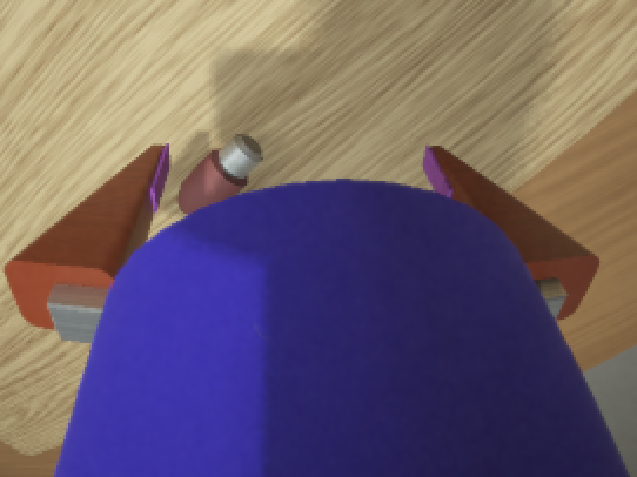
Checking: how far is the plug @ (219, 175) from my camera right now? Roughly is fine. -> 19 cm
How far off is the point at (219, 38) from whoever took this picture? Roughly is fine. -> 18 cm
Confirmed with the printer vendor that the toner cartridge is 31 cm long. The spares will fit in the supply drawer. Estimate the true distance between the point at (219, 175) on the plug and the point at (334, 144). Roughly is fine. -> 5 cm
